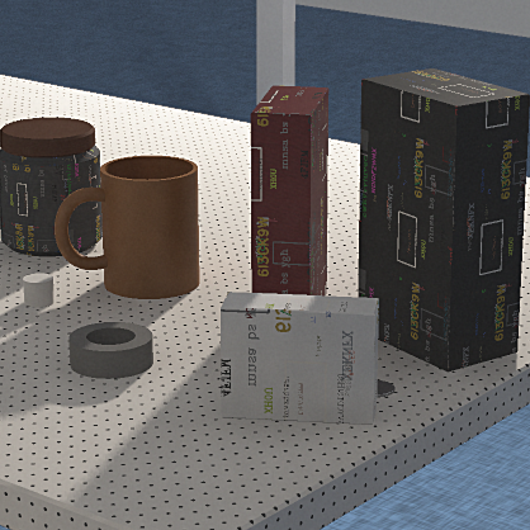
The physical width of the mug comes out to 10.3 centimetres.
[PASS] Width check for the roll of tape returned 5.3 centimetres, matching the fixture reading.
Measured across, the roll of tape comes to 5.3 centimetres.
